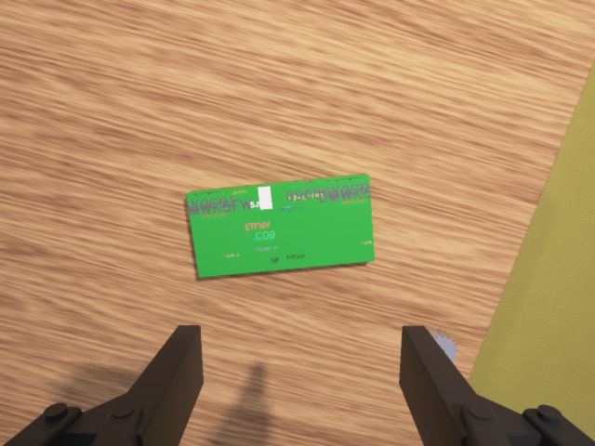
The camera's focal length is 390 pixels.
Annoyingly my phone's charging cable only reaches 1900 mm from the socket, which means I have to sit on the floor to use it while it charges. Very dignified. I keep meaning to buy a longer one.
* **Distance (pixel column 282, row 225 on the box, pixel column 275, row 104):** 115 mm
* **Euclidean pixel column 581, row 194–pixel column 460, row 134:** 844 mm
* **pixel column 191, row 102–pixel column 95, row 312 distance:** 243 mm
